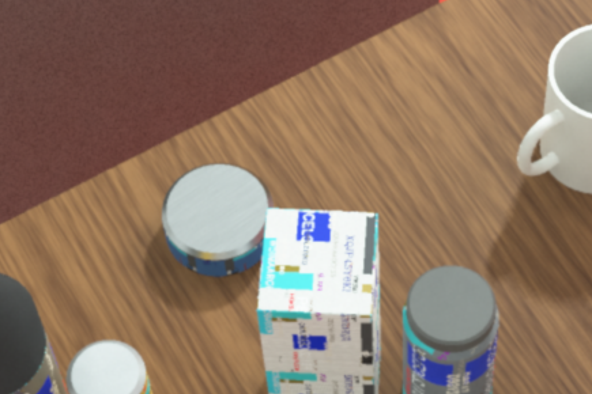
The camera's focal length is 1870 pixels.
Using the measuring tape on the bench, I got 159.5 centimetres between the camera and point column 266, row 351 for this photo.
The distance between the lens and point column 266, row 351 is 159.5 centimetres.
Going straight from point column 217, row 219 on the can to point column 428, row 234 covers 21.1 centimetres.
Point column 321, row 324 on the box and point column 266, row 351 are 7.6 centimetres apart.
